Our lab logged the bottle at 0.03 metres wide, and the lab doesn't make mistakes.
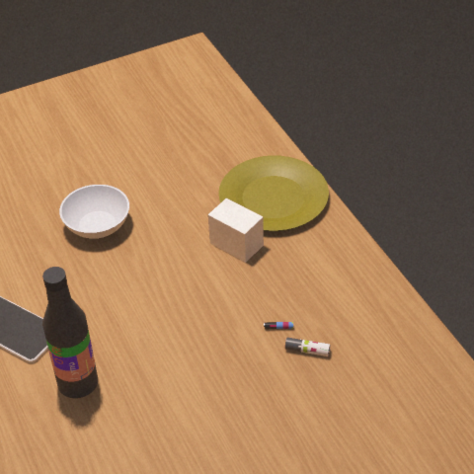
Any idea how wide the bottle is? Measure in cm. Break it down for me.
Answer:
Physical size = 3.0 cm (given)
Answer: 3.0 cm
